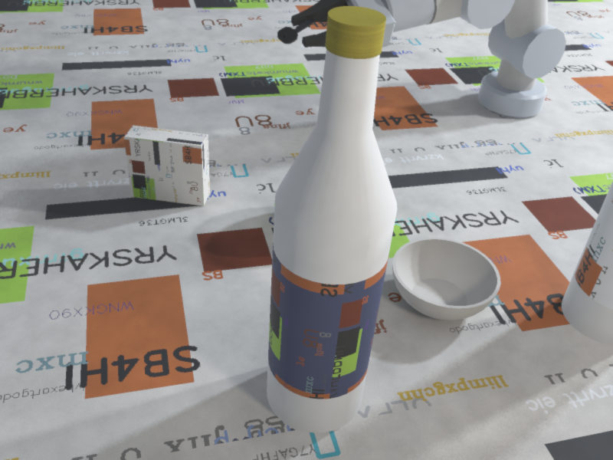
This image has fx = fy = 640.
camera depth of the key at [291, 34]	738 mm
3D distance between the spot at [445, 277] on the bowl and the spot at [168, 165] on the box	308 mm
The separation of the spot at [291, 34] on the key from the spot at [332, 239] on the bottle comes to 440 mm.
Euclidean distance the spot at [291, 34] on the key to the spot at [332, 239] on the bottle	440 mm
